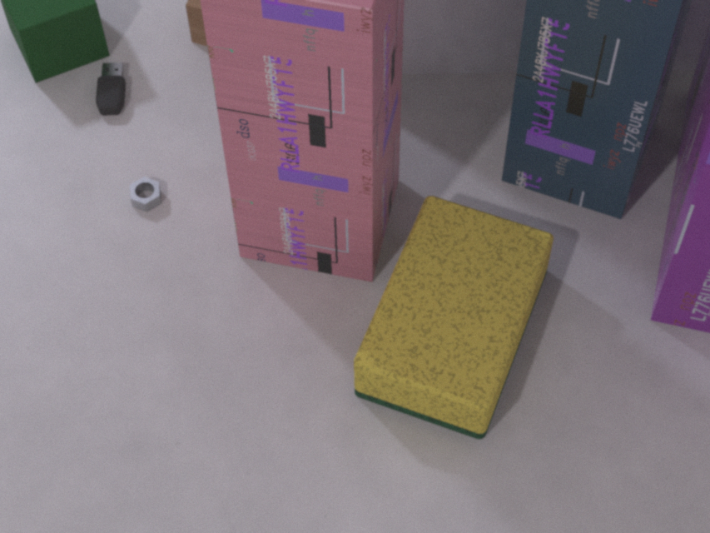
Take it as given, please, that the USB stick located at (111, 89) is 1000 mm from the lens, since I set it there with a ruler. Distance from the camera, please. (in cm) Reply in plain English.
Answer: The depth of the USB stick located at (111, 89) is 100 cm.
